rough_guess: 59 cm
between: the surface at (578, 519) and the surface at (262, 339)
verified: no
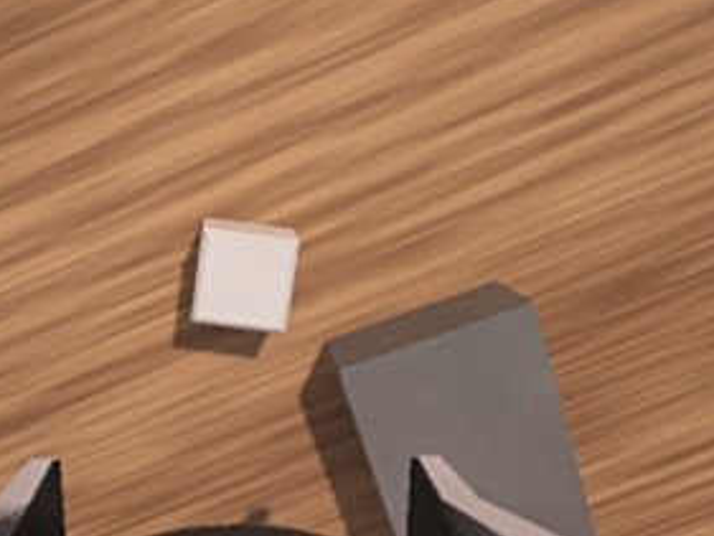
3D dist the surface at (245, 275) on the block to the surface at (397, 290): 5 cm
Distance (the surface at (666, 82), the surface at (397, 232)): 8 cm
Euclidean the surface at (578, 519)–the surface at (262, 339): 10 cm
